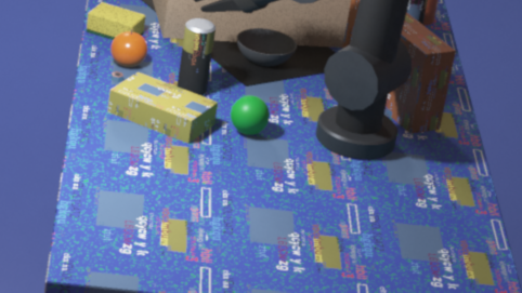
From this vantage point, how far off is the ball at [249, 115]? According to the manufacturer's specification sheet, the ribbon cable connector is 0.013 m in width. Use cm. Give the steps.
Actual span: about 6.4 cm
Edge pixels: (231, 115), (269, 115)
Apparent span = 269 - 231 = 38 px
Focal length: about 1890 px
Depth = focal length * actual span / apparent span = 1890 * 6.4 / 38 = 318.3 cm
